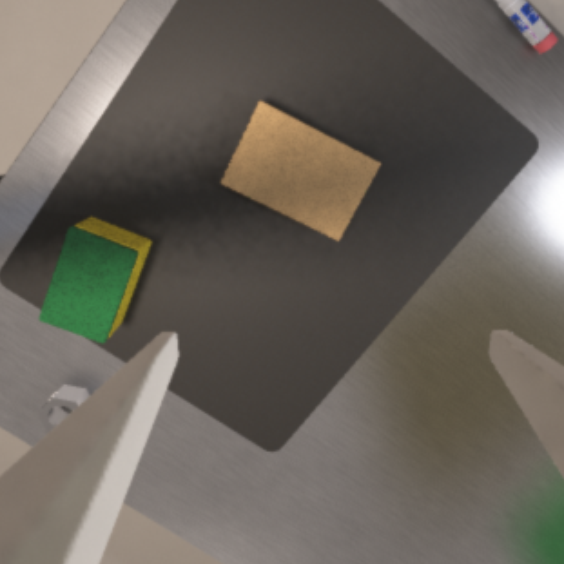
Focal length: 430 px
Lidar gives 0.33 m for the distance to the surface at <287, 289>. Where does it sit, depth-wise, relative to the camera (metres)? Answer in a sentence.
It's 0.33 m away.
